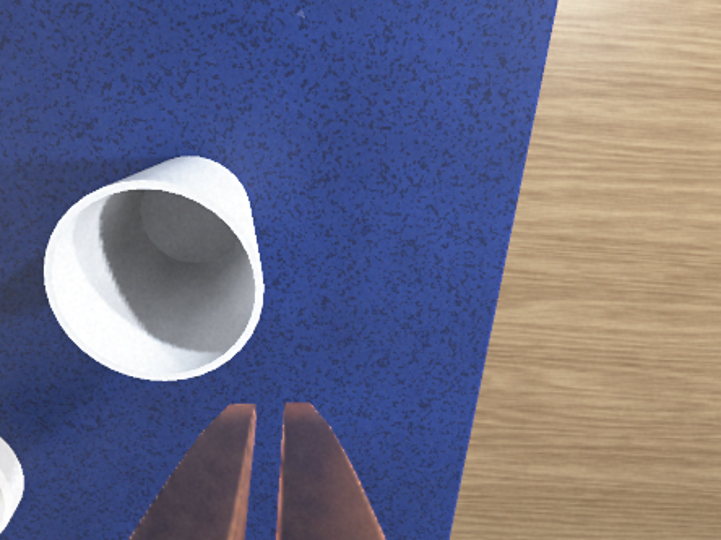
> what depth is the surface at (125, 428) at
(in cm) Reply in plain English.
Approximately 37 cm.
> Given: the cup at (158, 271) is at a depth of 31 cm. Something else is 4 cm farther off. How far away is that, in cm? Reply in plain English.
It works out to 35 cm.
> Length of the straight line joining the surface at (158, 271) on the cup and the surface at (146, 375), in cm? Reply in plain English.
I get 7.2 cm.
